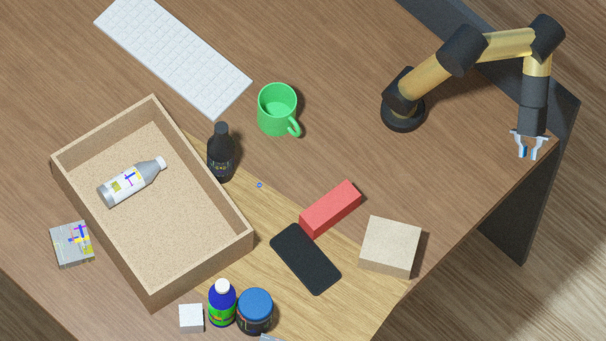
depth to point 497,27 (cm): 616
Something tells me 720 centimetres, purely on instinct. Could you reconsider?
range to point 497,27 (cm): 616
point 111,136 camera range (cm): 511
